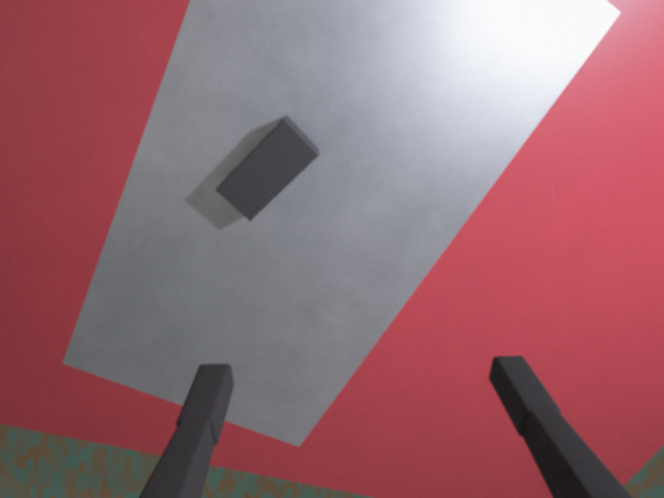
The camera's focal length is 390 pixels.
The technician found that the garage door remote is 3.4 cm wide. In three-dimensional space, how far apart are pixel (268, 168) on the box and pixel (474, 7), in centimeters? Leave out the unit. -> 20.5
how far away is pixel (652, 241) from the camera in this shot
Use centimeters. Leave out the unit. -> 39.3
